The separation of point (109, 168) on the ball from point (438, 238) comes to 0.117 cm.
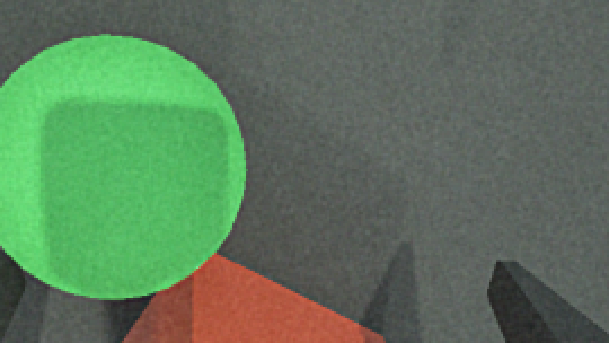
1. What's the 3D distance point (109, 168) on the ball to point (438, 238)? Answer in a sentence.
I think there's been a mix-up: it looks like 0.117 m, not 0.117 cm.
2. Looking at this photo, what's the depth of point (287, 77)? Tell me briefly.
0.148 m.
